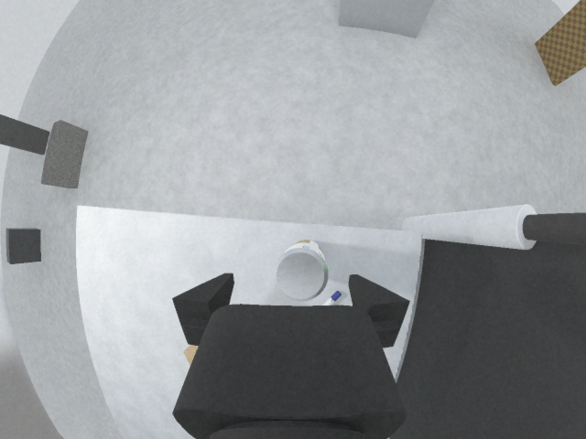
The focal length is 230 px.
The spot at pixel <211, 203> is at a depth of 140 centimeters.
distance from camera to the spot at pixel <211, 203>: 140 centimeters
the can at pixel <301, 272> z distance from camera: 28.9 centimeters
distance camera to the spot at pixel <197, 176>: 141.6 centimeters
